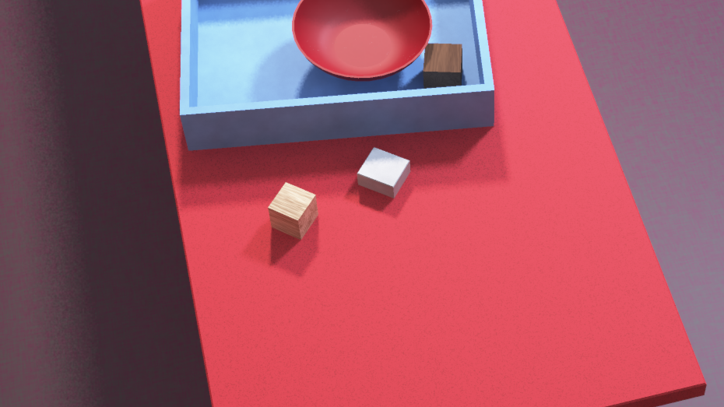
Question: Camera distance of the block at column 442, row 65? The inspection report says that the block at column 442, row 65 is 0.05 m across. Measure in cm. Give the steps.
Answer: Physical size ≈ 5.0 cm (given)
Endpoints: (423, 65), (462, 65)
Apparent size = 462 − 423 = 39 px
Focal length ≈ 1590 px
Distance from the camera = focal length × physical size / apparent size = 1590 × 5.0 / 39 = 203.8 cm
